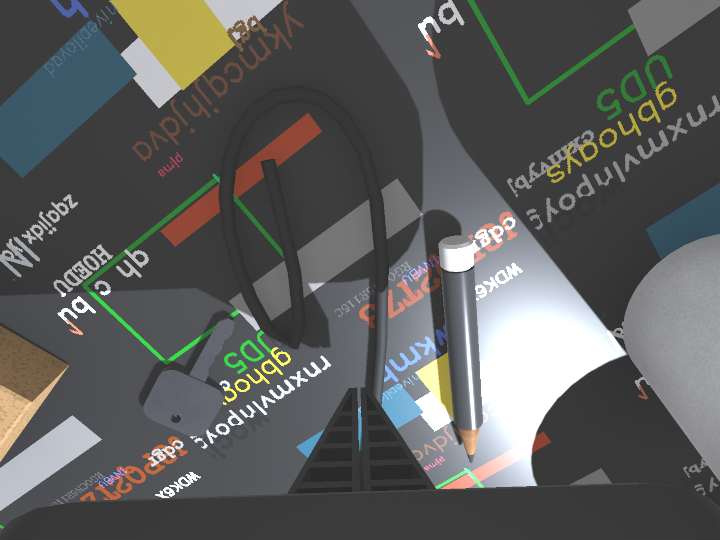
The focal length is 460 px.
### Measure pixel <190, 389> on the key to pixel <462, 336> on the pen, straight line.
10 cm.

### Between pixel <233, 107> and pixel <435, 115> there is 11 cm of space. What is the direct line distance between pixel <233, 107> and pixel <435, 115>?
11 cm.

